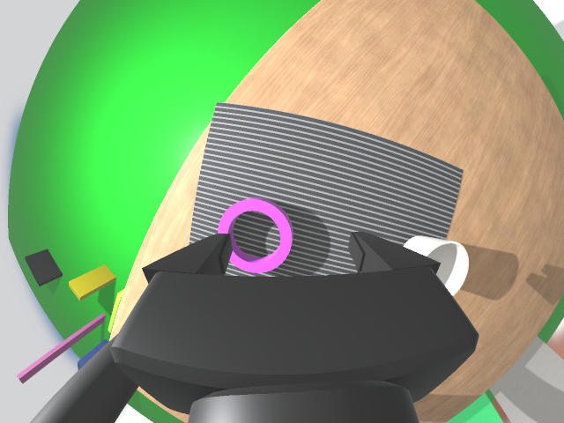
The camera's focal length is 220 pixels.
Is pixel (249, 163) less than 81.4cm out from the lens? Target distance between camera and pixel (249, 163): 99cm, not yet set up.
yes
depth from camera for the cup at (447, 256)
Seen from the camera, the cup at (447, 256) lies at a depth of 25.8cm.
